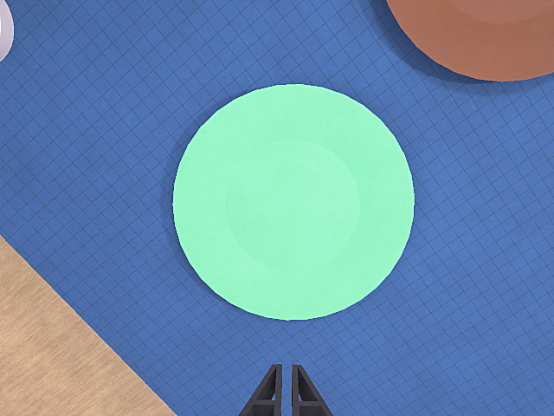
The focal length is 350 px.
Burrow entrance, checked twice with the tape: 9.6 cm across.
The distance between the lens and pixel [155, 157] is 38.8 cm.
